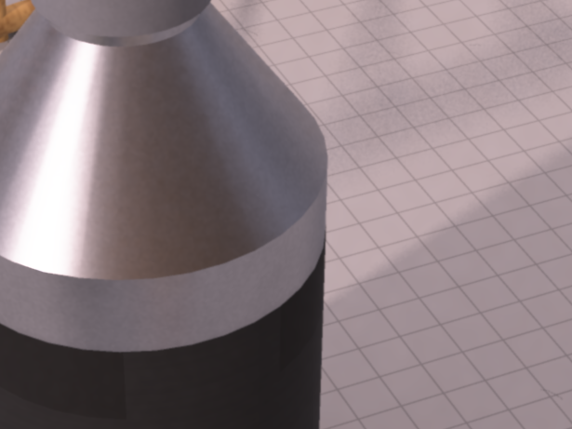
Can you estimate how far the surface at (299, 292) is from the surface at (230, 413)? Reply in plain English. Somewhere around 2.4 centimetres.
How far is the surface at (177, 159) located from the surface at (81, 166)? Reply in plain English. My estimate is 1.5 centimetres.
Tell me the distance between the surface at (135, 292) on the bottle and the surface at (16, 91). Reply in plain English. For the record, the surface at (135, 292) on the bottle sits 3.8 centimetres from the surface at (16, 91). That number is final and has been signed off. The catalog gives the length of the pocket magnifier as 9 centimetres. Straight line: 3.8 centimetres.
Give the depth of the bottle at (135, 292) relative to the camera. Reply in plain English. The camera is 31.4 centimetres from the bottle at (135, 292).
